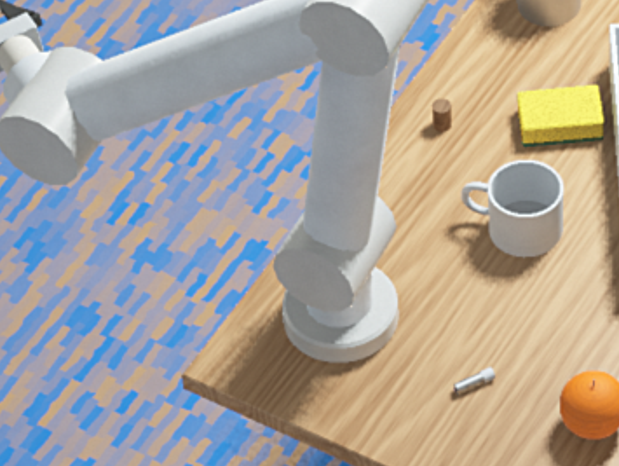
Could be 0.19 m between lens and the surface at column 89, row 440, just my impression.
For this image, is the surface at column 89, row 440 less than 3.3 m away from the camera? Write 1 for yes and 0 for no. 0
